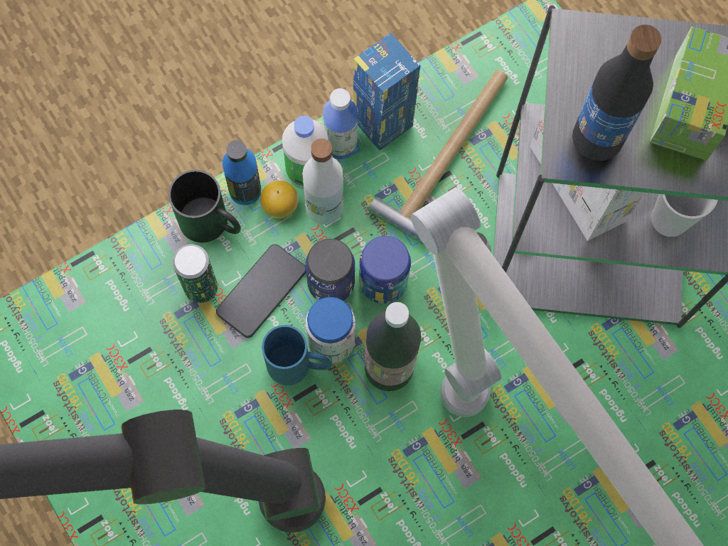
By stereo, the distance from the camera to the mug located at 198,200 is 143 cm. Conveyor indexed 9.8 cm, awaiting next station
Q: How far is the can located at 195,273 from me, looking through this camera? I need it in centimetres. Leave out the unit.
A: 129.9
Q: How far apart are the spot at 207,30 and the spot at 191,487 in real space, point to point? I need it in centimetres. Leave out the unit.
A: 144.3
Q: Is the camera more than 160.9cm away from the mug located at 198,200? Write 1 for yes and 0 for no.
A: 0
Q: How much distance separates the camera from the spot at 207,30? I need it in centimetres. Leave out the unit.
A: 219.9
